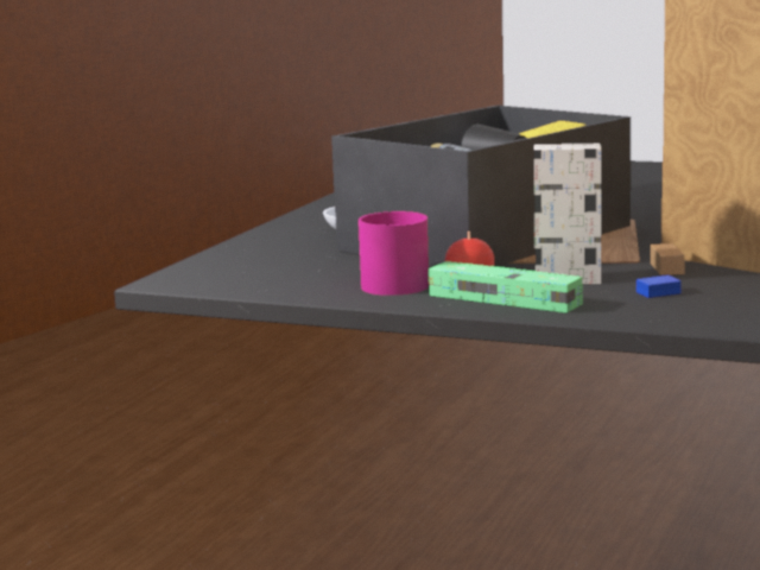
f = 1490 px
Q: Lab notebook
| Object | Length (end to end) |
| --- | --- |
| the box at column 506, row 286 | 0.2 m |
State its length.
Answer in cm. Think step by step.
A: Actual size = 20.0 cm (given)
Answer: 20.0 cm
